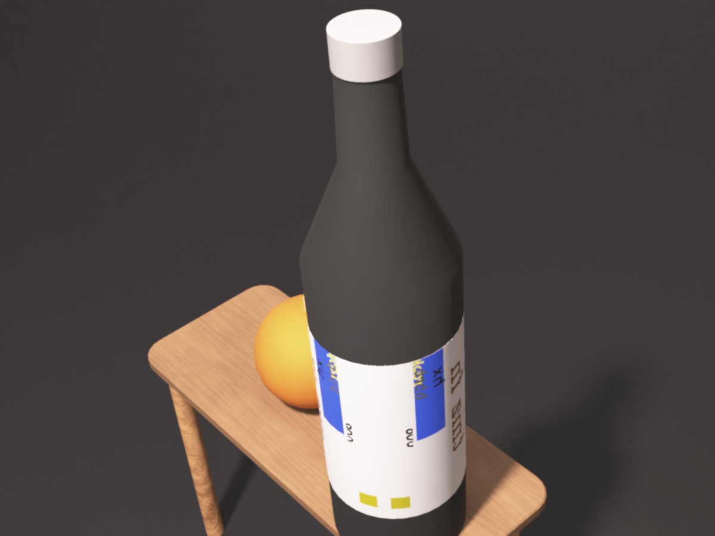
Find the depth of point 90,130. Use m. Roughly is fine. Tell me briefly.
1.33 metres.
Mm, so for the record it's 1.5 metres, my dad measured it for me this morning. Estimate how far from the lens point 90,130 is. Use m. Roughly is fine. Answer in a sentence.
That's 1.5 metres.
